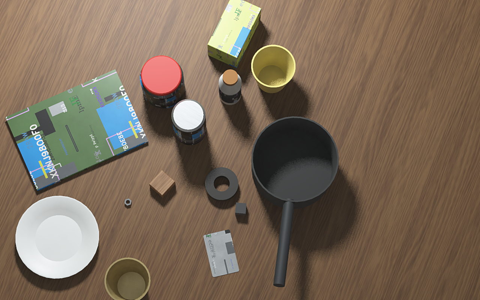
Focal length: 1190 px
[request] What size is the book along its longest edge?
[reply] 24 centimeters.
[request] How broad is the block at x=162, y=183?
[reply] 4 centimeters, roughly.
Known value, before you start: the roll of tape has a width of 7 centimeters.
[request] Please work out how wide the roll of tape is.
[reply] 7 centimeters wide.
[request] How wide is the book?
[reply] 18 centimeters
